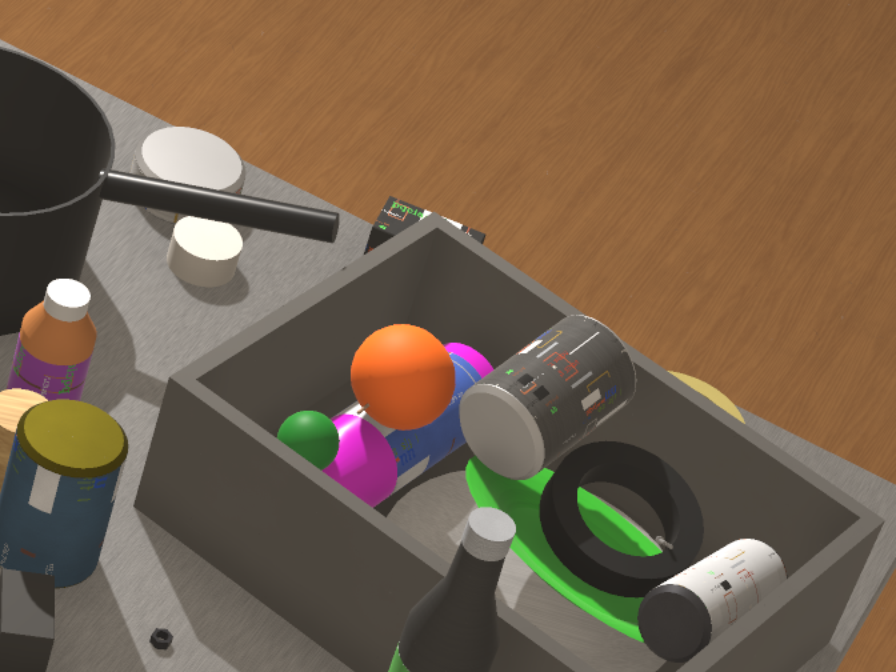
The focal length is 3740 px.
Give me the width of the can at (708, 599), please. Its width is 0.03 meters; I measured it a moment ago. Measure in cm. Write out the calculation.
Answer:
Real size = 3.0 cm (your figure)
There's nothing to calculate: the width is 3.0 cm.
